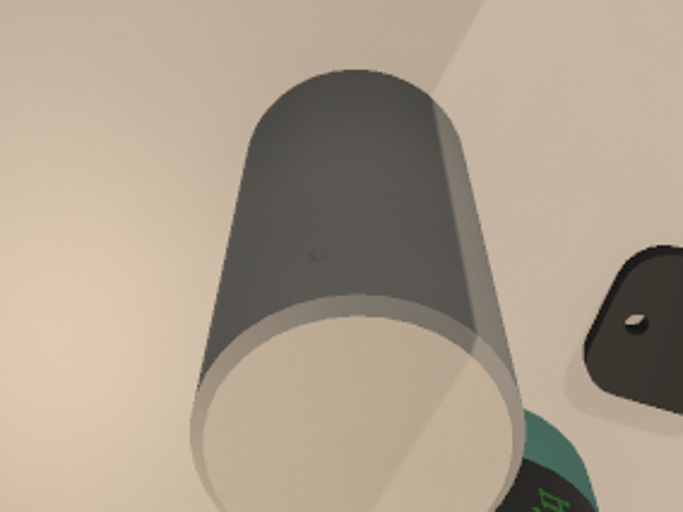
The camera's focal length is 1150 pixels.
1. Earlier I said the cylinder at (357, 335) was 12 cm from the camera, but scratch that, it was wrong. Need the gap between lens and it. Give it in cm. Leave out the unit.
10.9
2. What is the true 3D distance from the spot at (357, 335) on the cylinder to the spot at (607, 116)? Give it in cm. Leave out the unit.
8
